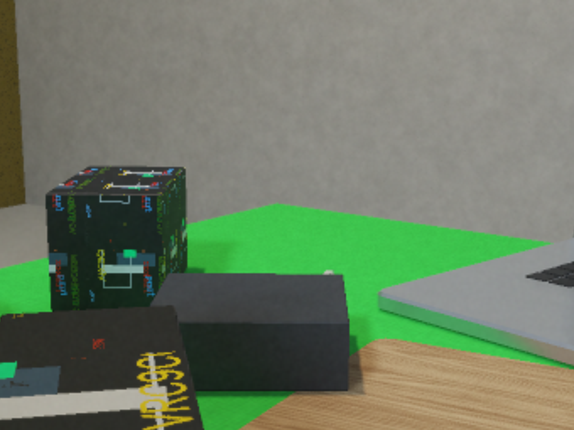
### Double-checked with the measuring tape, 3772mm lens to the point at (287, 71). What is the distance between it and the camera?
3772mm

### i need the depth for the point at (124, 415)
Around 300mm

